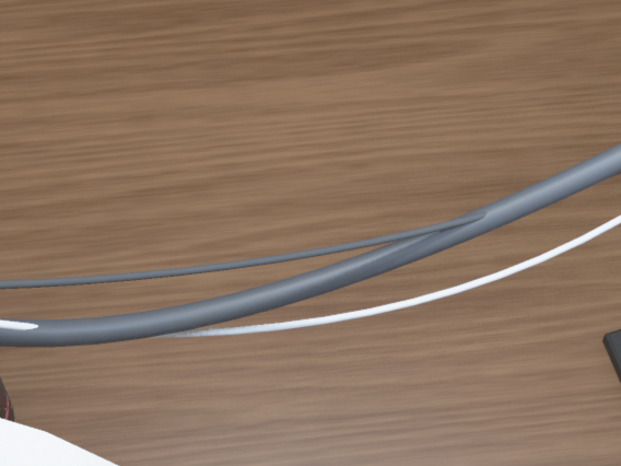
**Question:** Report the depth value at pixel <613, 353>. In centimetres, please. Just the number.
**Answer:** 107.2

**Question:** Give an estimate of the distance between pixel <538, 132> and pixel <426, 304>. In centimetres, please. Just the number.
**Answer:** 14.7

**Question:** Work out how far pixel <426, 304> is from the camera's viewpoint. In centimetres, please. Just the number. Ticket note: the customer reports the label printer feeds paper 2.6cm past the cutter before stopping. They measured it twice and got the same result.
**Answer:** 110.2

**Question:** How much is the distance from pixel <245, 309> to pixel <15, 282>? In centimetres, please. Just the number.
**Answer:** 11.6

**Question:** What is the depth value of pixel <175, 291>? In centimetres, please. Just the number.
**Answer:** 110.6

